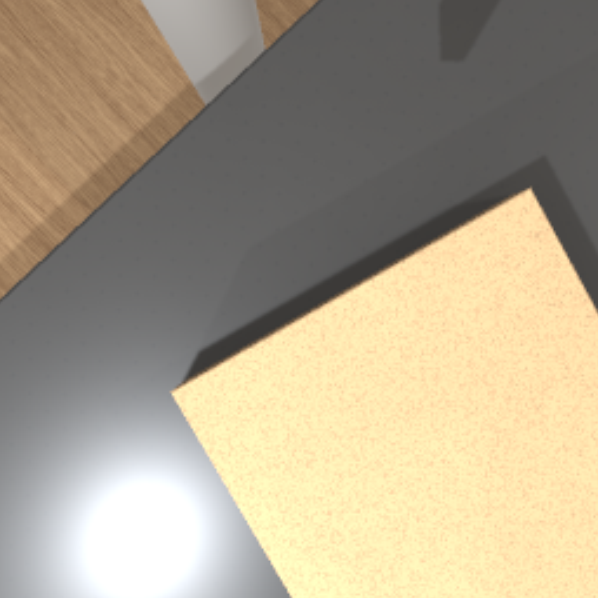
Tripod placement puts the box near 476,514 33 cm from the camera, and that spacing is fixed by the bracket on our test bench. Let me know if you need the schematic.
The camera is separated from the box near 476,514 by 33 cm.
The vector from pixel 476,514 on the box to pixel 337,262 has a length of 12.5 cm.
